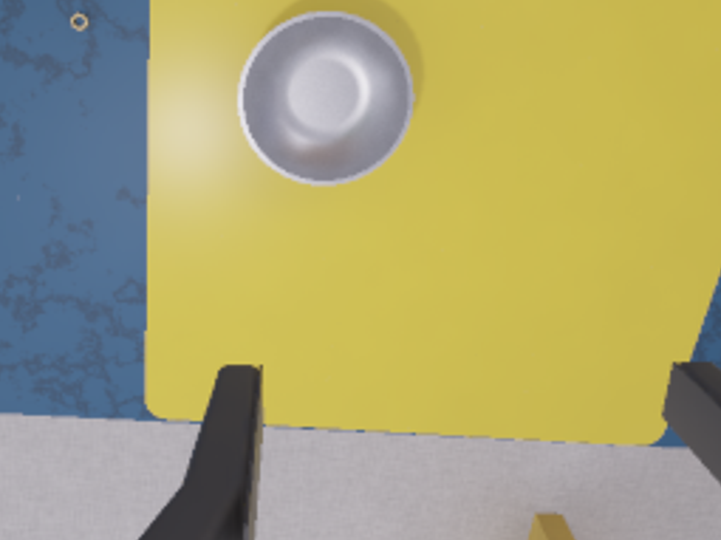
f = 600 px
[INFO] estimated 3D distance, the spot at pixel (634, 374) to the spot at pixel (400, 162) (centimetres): 26.7
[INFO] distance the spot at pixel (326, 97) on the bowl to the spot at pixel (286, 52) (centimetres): 4
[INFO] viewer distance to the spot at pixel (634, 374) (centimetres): 52.2
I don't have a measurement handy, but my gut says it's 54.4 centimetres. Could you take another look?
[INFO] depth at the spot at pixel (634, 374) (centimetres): 52.2
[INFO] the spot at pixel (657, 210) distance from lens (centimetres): 45.6
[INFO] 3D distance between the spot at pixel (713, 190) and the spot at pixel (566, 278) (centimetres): 11.9
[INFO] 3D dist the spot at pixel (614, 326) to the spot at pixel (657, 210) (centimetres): 9.8
